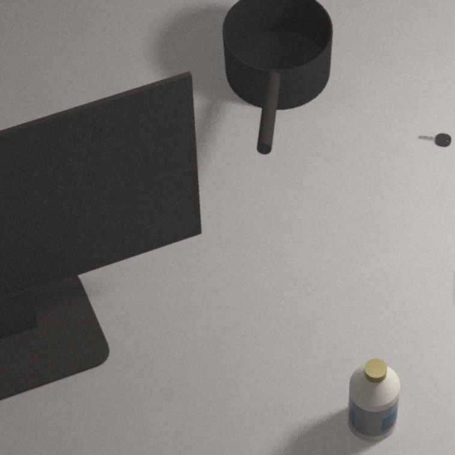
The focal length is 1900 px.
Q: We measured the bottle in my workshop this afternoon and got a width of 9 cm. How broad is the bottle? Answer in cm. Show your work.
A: Physical span ~ 9.0 cm (your figure)
No estimate is needed, so the answer is 9.0 cm.
